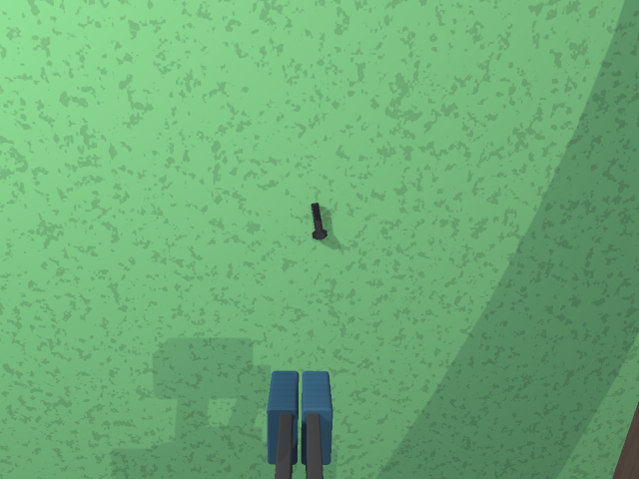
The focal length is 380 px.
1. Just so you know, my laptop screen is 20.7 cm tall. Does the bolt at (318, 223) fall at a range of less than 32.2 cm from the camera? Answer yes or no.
yes
